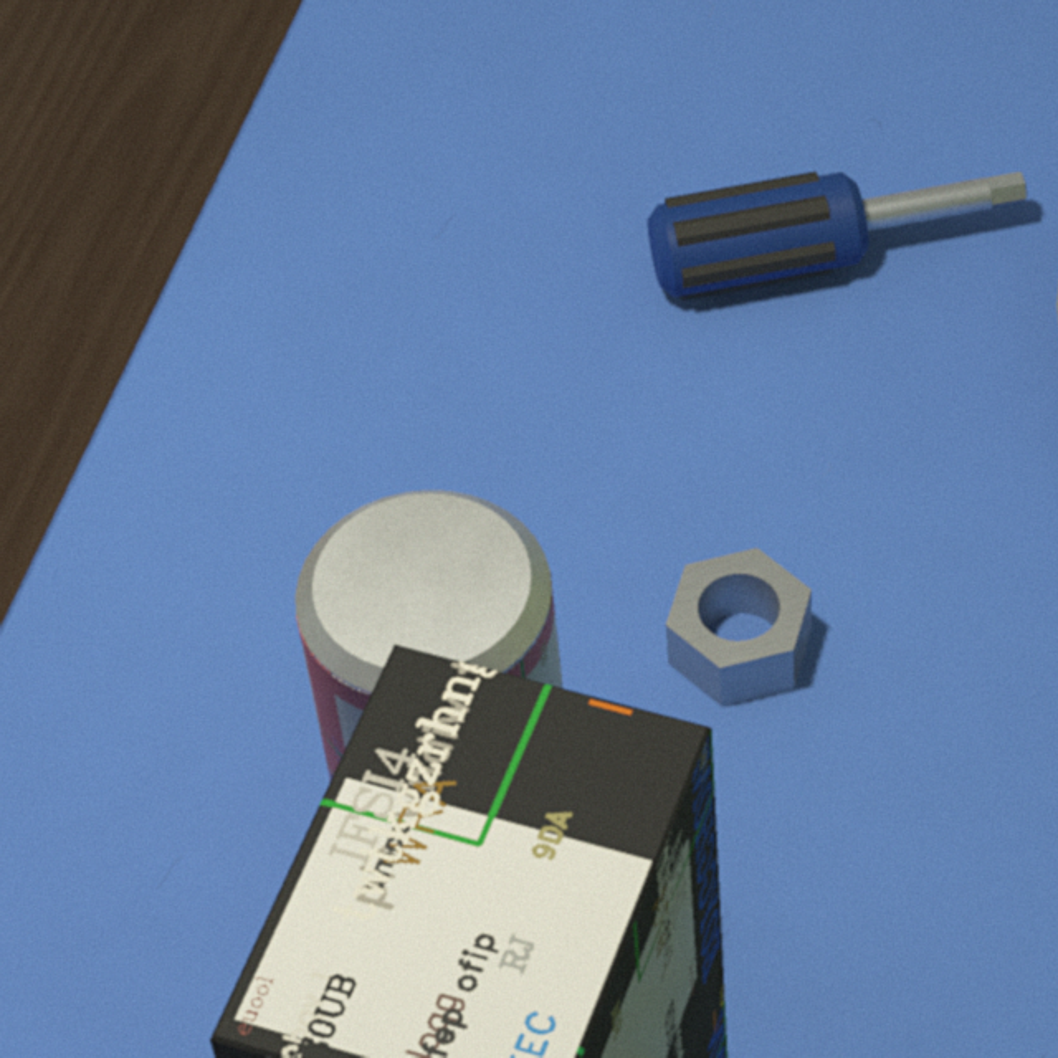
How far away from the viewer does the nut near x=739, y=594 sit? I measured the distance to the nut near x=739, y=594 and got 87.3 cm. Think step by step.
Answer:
Distance = 87.3 cm (given)
There's nothing to calculate: the depth is 87.3 cm.
